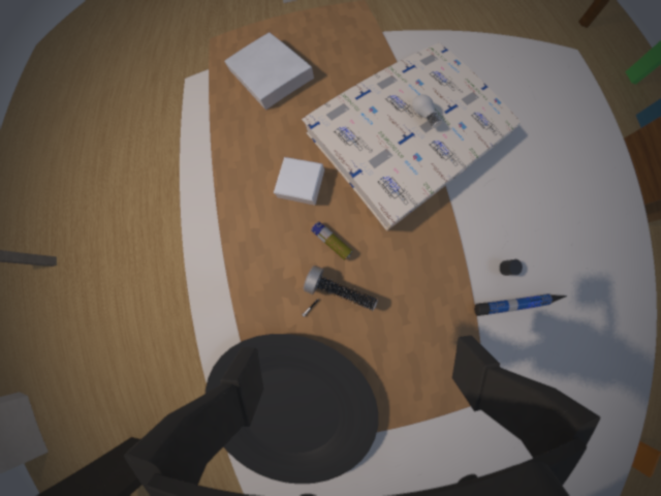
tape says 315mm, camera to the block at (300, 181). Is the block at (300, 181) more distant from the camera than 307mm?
Yes
